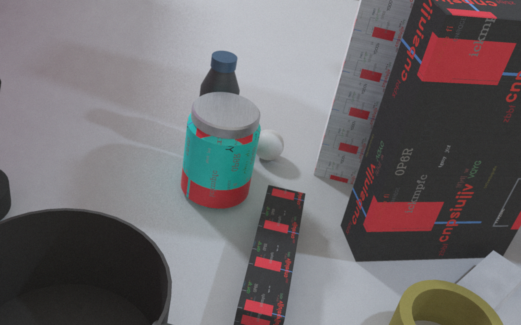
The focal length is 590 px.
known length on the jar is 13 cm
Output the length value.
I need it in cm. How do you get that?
Actual size = 13.0 cm (as stated)
There's nothing to calculate: the length is 13.0 cm.
